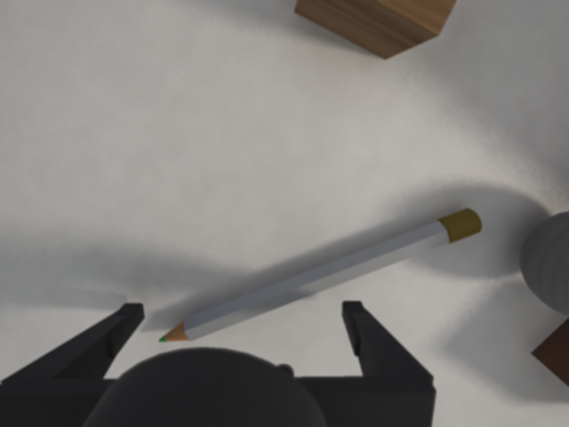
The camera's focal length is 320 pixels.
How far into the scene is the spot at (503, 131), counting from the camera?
About 125 millimetres
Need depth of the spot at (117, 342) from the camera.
About 110 millimetres
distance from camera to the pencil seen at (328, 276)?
About 127 millimetres
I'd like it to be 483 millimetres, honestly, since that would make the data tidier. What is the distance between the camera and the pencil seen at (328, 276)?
About 127 millimetres
